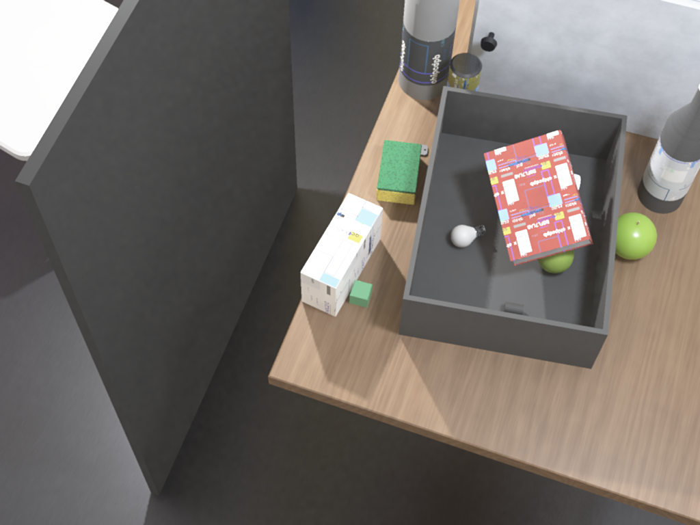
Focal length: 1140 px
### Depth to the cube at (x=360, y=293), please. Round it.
1.8 metres

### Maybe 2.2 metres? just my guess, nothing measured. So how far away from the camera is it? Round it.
1.8 metres

